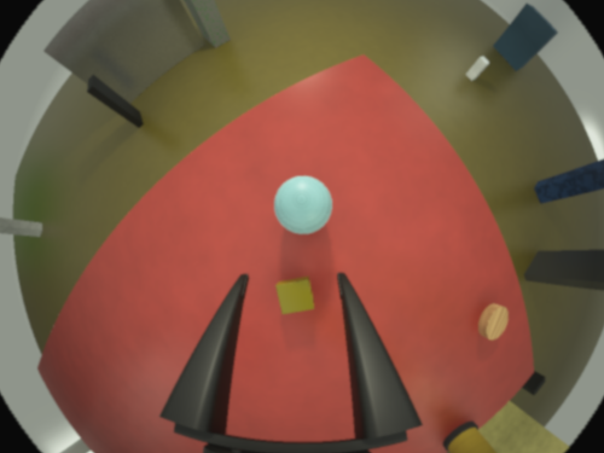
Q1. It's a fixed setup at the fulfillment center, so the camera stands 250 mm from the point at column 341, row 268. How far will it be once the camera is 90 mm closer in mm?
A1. 160 mm

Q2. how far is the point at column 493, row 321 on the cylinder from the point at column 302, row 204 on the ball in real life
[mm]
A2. 329 mm

